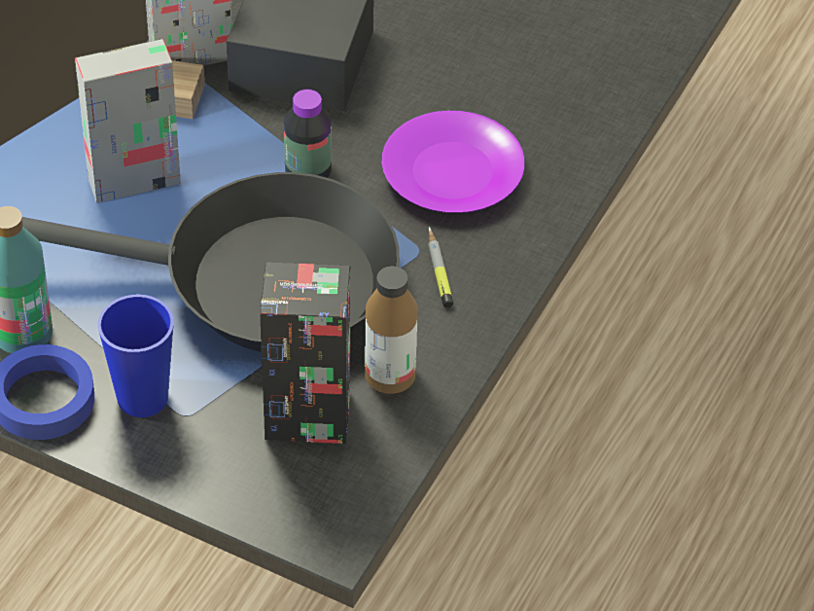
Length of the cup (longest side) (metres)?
0.12
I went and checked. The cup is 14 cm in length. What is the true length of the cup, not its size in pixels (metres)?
0.14
